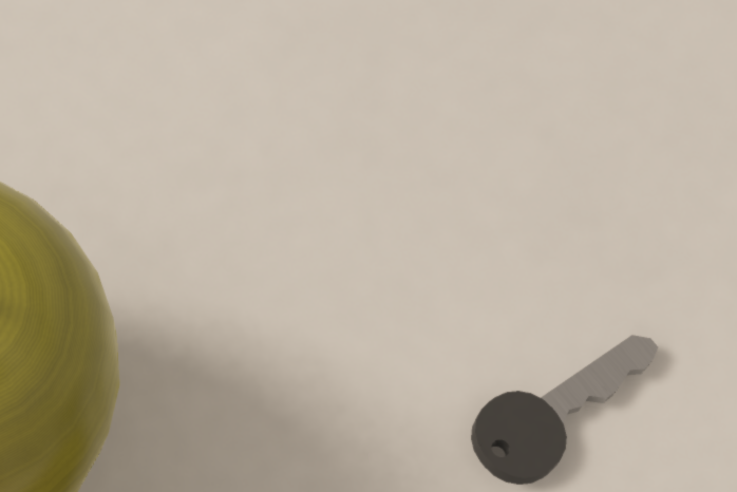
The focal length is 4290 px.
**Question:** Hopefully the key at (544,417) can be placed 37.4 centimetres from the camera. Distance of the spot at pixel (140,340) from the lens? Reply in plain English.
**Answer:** The spot at pixel (140,340) has a depth from the camera of 90.1 centimetres.

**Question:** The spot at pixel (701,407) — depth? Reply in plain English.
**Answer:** The distance between the lens and the spot at pixel (701,407) is 92.4 centimetres.

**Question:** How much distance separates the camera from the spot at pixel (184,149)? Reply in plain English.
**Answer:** Seen from the camera, the spot at pixel (184,149) lies at a depth of 92.3 centimetres.

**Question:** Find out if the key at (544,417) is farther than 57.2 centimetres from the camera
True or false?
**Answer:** true

